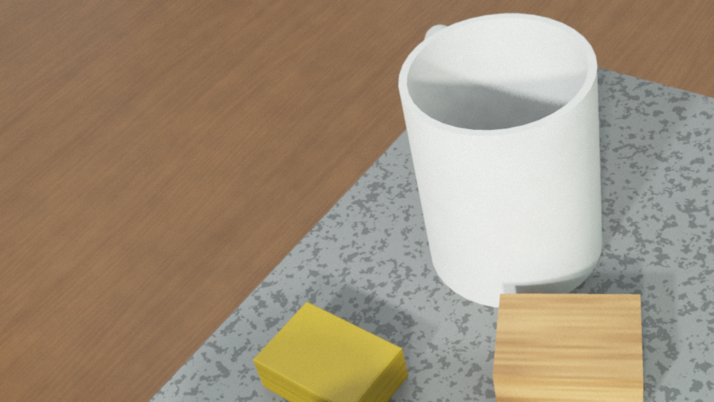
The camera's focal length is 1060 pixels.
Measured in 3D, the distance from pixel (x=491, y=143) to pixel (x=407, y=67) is 2.1 in.
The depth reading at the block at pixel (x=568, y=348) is 15.2 in.
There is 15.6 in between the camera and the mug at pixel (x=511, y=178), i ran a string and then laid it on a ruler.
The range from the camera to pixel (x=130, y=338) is 63.7 in.
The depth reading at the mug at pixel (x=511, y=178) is 15.6 in.
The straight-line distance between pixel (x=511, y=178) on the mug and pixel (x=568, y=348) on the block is 2.7 in.
